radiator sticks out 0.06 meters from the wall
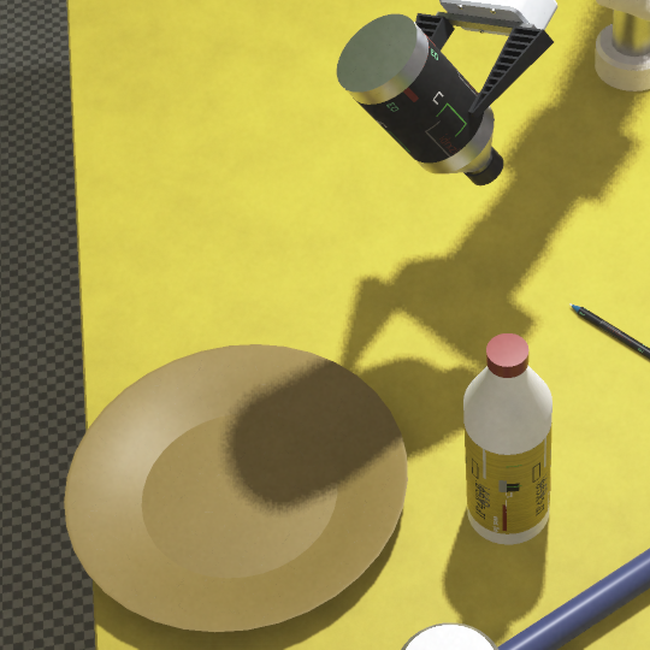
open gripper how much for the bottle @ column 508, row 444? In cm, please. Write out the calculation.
Depth ≈ 129.9 cm
Opposite edges: (465, 438), (550, 438)
Size in the image = 550 − 465 = 85 px
Focal length ≈ 1780 px
True size = depth × size in the image ÷ focal length = 129.9 × 85 ÷ 1780 = 6.2 cm
